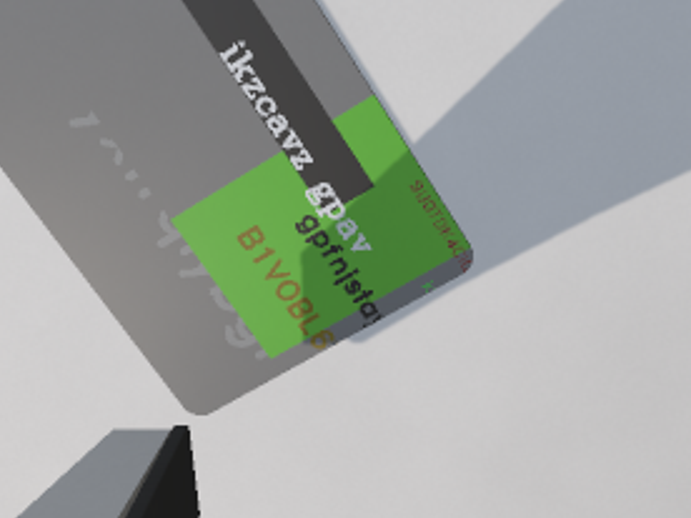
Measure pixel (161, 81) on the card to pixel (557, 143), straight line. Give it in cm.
5.8
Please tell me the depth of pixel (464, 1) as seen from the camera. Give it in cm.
10.4
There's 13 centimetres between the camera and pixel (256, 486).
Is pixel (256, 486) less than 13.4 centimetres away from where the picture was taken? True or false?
true
